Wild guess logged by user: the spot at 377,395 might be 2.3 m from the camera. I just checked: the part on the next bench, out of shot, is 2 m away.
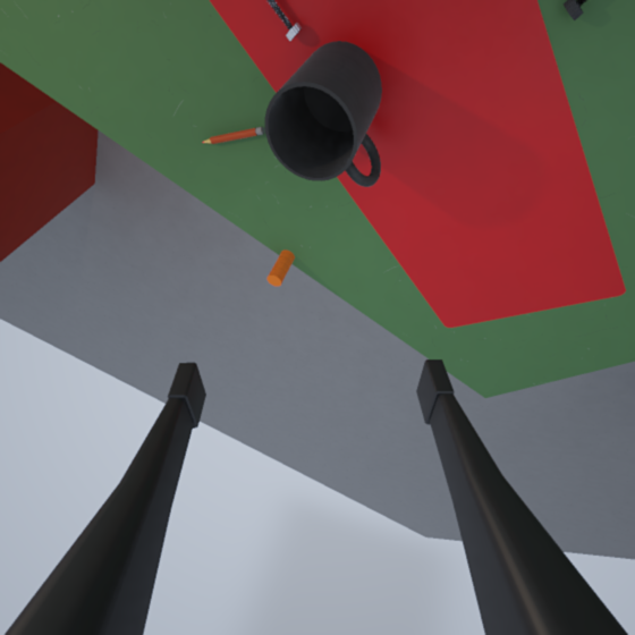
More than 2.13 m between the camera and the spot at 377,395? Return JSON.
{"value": true}

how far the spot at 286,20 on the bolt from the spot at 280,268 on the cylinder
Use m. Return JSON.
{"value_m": 0.28}

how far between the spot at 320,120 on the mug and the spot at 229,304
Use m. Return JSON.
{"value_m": 1.95}

